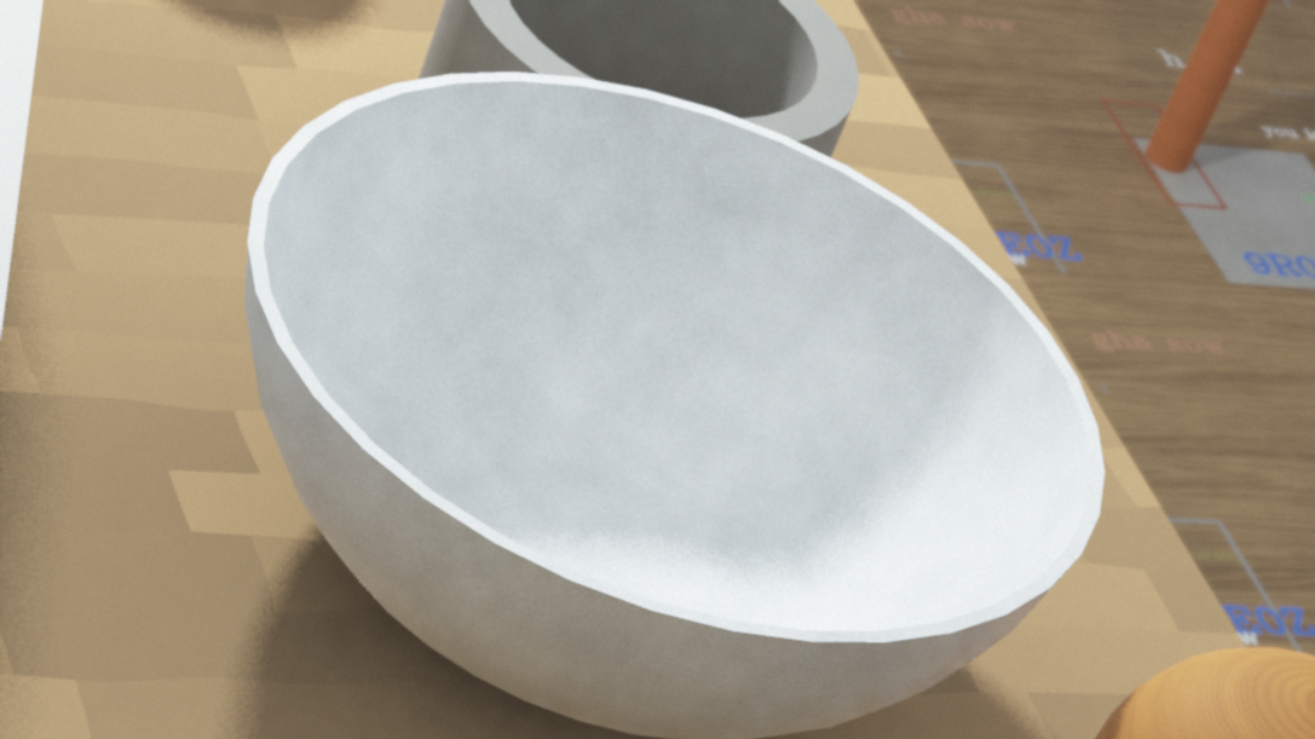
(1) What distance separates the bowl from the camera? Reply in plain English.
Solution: I'd say 86.2 cm.
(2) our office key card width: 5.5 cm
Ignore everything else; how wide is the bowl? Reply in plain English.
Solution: My estimate is 16.7 cm.
